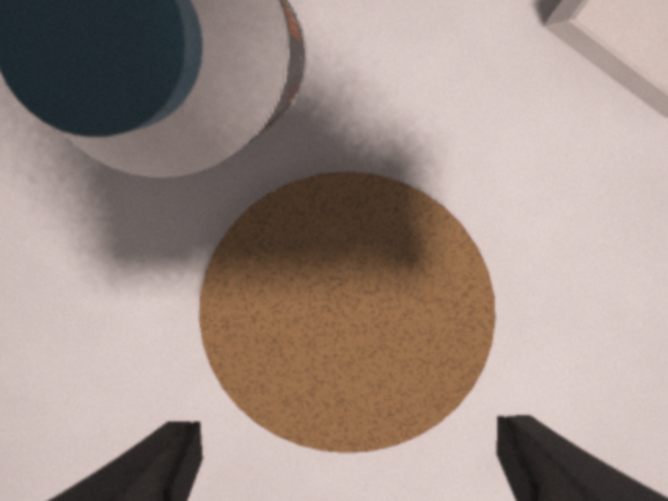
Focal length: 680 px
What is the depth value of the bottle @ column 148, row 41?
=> 10.2 cm, roughly.
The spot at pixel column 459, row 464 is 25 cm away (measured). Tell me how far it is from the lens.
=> From what you told me, 25 cm.
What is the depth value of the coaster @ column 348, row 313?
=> 23.1 cm.
